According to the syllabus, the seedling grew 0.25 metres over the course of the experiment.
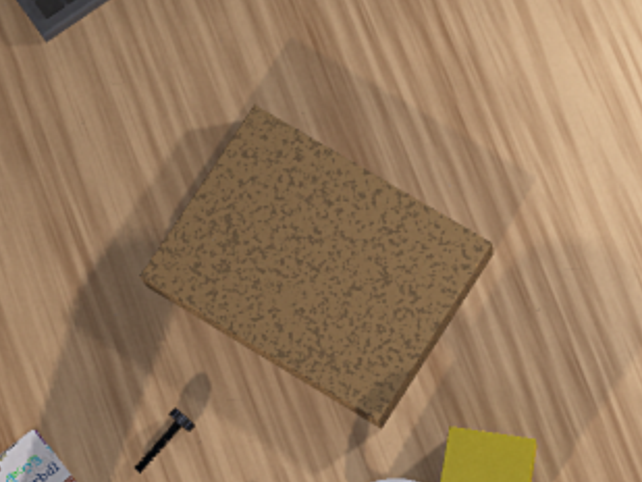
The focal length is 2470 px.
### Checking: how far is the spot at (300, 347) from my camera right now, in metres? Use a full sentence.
Along the camera's viewing axis, the spot at (300, 347) is 1.68 metres out.

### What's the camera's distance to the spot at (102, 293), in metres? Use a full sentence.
The distance from the camera to the spot at (102, 293) is 1.74 metres.

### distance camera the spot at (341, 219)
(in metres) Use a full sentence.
The depth at the spot at (341, 219) is 1.7 metres.

